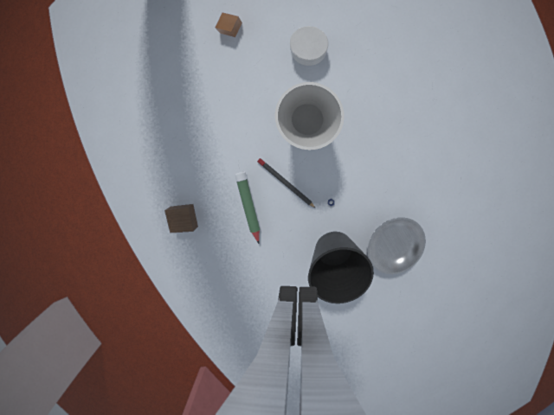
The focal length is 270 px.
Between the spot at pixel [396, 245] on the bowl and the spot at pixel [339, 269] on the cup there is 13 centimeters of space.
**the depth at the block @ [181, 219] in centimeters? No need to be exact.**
51 centimeters from the camera.

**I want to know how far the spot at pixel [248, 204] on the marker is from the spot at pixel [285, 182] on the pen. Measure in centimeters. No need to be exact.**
I get 8 centimeters.

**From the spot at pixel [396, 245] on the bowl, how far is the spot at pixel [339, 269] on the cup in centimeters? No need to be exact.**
It comes to 13 centimeters.

